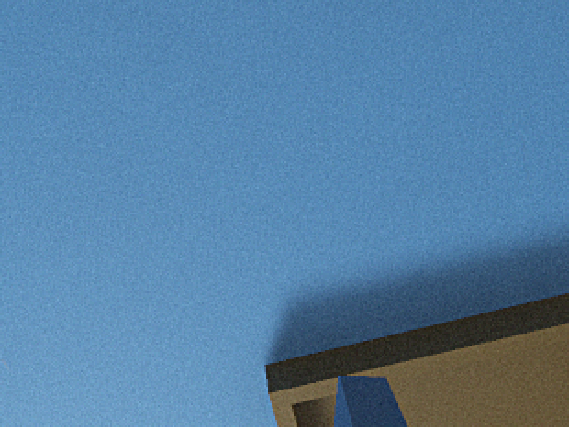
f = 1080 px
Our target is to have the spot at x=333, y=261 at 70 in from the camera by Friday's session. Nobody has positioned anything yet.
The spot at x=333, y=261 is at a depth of 12.9 in.
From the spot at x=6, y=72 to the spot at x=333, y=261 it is 4.4 in.
